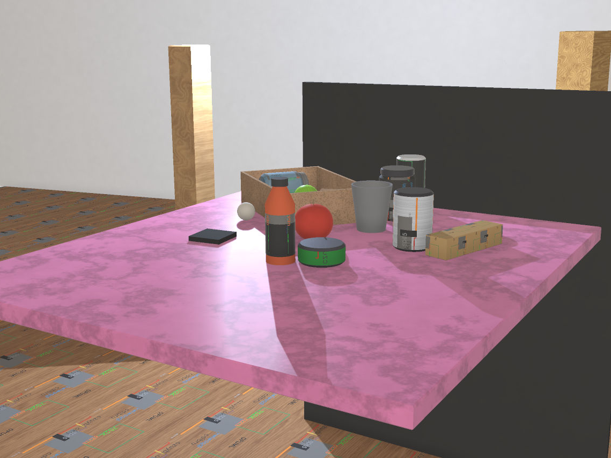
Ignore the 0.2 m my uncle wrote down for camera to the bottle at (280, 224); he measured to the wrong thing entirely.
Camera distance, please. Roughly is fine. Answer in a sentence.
It's roughly 1.4 m from the lens.
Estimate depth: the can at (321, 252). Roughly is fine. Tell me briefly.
Somewhere near 1.4 m.
